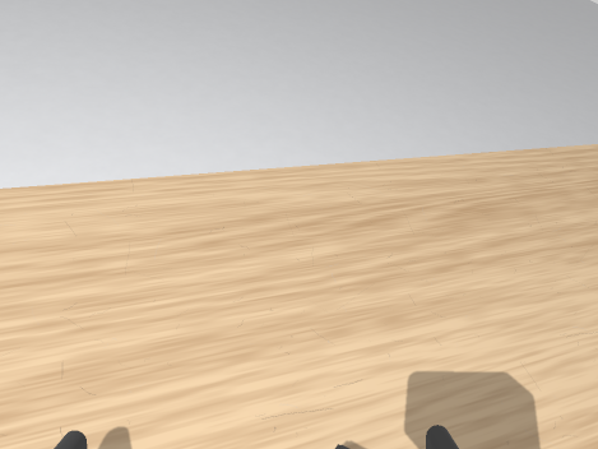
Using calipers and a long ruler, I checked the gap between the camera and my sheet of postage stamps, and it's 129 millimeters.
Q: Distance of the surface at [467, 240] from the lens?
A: 265 millimeters.
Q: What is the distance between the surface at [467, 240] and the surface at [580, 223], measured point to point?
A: 94 millimeters.
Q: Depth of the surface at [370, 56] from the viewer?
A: 2520 millimeters.
